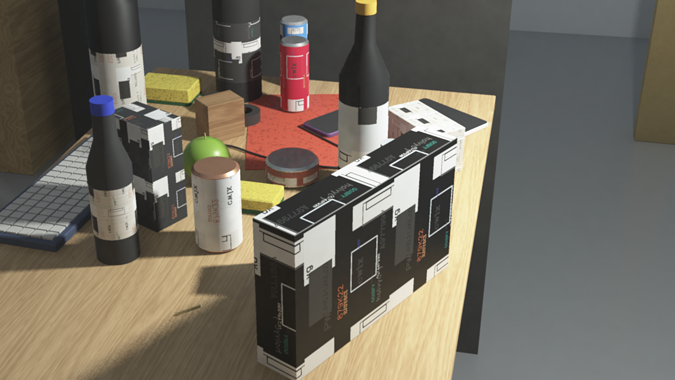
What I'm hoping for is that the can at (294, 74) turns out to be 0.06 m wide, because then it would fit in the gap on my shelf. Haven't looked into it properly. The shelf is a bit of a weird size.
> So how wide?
0.05 m
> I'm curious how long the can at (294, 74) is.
0.14 m
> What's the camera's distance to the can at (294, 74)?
1.73 m
